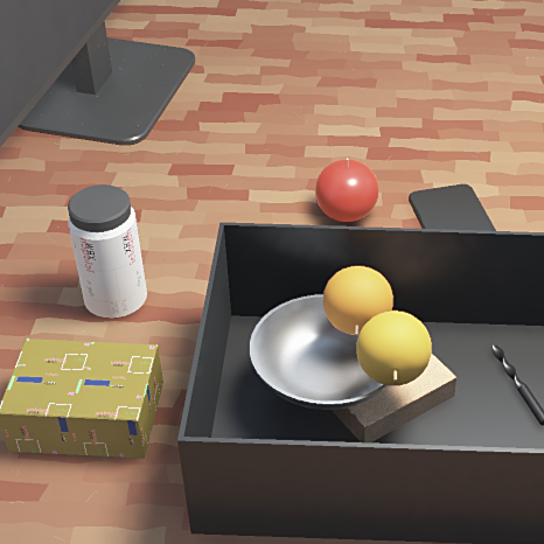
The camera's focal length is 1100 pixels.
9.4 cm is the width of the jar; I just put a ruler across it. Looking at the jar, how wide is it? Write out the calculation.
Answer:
Physical size = 9.4 cm (as stated)
No estimate is needed, so the answer is 9.4 cm.
